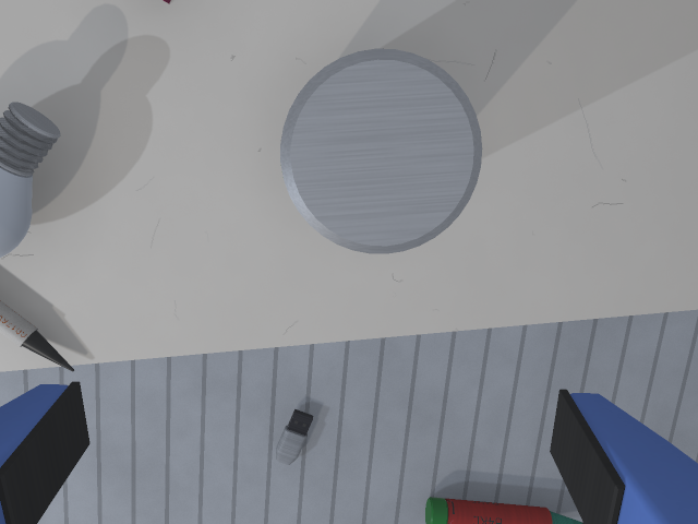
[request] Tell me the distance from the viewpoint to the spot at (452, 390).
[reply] The depth is 35.9cm.
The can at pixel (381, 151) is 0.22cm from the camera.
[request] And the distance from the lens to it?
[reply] 0.22cm can't be right. It looks like about 21.3cm.
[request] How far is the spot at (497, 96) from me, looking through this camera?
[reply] Roughly 31.7cm.
